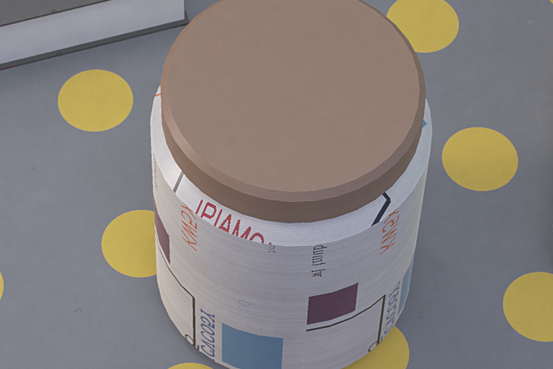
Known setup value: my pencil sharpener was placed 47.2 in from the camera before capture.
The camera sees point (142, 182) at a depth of 28 in.
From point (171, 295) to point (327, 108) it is 3.8 in.
